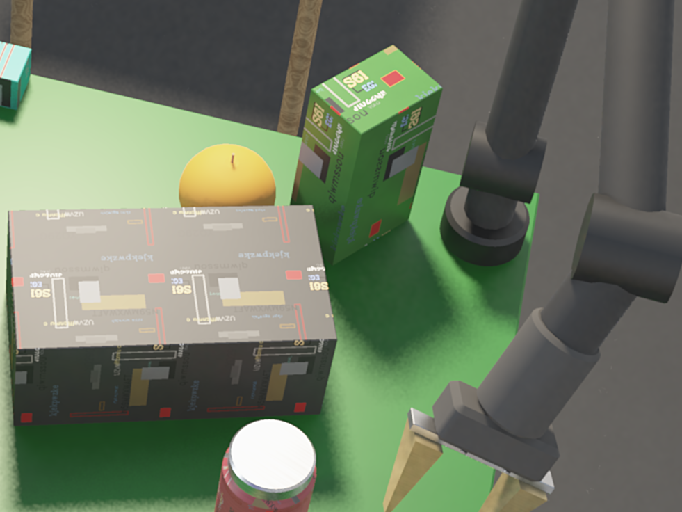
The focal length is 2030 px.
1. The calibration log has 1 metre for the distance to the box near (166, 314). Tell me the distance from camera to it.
1 metre
